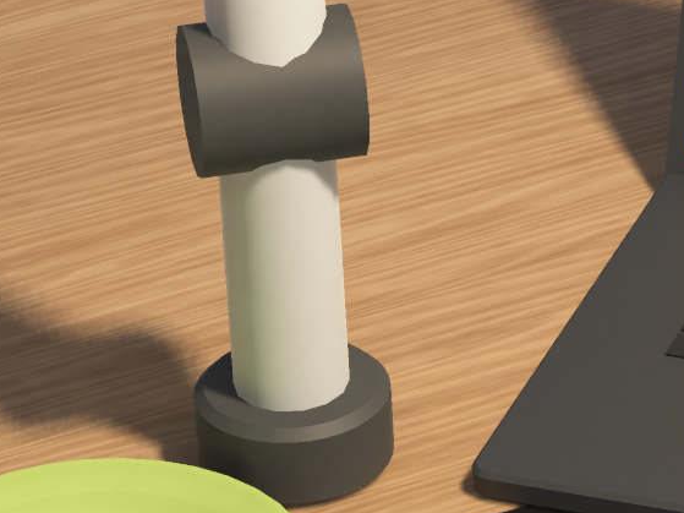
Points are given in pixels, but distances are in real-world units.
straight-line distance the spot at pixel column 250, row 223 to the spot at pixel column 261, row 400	8 cm
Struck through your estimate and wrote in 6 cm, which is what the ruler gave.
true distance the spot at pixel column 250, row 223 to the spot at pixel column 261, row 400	6 cm
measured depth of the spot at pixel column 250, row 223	166 cm
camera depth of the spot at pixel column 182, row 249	183 cm
